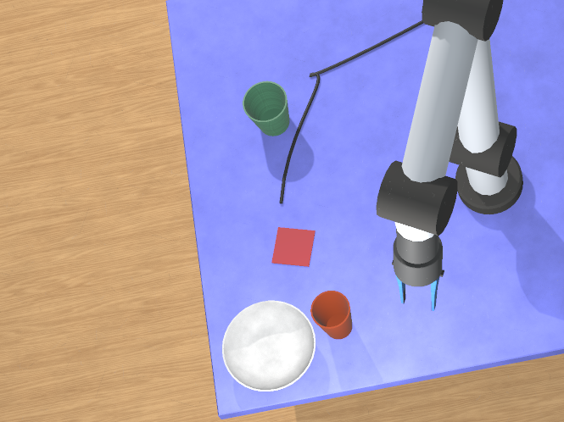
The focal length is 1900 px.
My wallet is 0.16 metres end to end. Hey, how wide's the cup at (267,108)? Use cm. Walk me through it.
Depth ≈ 358.5 cm
Endpoints: (251, 87), (288, 126)
Size in the image = √((288 - 251)² + (126 - 87)²) = 54 px
Physical size = depth · size in the image / focal length = 358.5 · 54 / 1900 = 10.2 cm
